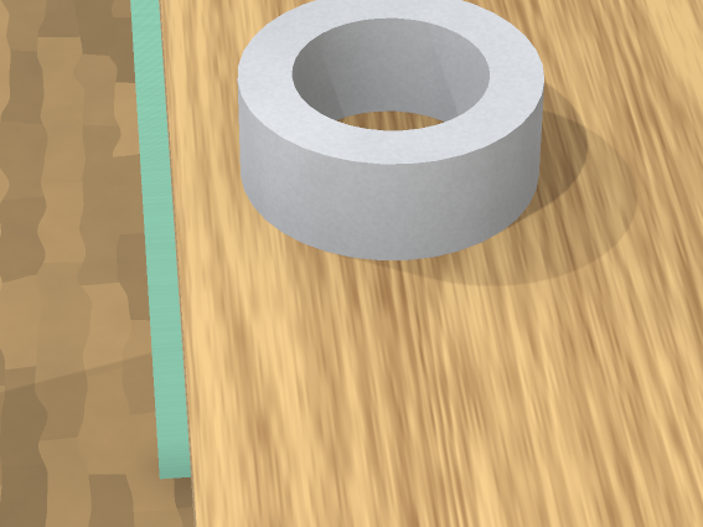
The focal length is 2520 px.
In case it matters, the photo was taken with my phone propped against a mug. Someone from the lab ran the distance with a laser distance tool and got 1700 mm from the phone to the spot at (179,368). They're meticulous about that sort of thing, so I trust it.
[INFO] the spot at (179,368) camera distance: 1700 mm
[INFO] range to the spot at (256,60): 421 mm
